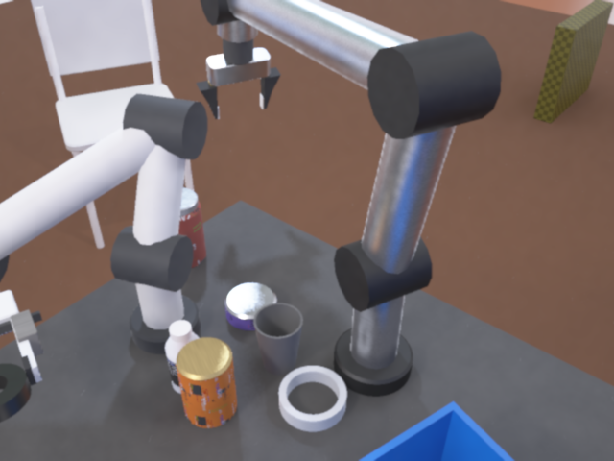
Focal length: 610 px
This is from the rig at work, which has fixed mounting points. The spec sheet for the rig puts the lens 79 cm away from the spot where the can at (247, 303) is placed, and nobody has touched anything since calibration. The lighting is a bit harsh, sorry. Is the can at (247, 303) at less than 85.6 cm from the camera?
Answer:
yep
